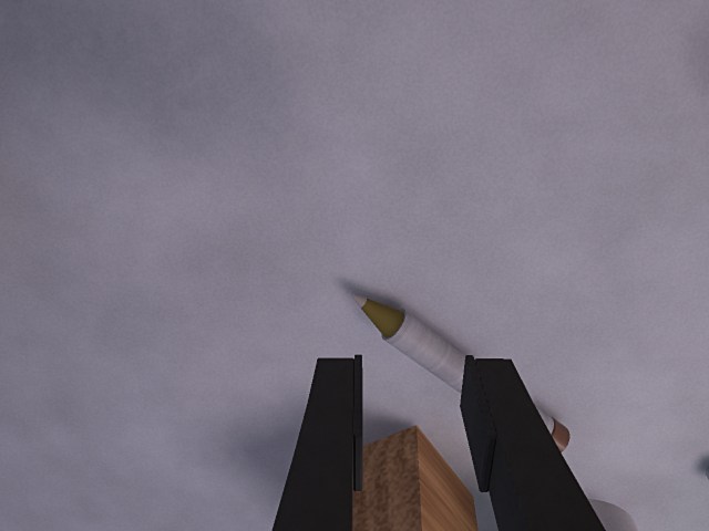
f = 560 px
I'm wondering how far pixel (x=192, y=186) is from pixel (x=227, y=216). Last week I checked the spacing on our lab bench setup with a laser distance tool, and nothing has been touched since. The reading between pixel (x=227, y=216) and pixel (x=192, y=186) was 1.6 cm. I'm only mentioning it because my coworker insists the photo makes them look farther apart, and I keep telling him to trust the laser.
1.6 cm
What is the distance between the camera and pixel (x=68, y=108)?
18.5 cm.
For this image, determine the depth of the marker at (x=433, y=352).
21.3 cm from the camera.
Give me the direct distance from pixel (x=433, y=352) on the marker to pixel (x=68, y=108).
It comes to 15.3 cm.
